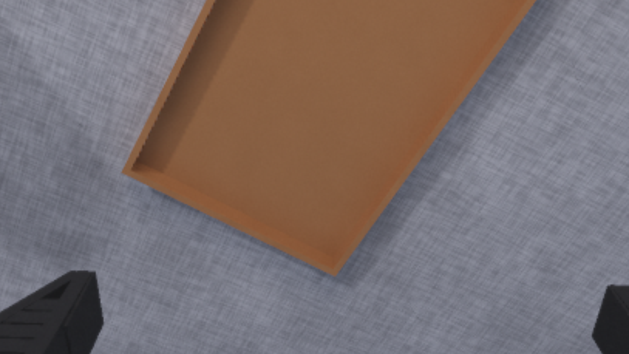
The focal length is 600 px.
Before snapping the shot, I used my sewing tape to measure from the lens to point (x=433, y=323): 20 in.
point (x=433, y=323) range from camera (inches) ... 20
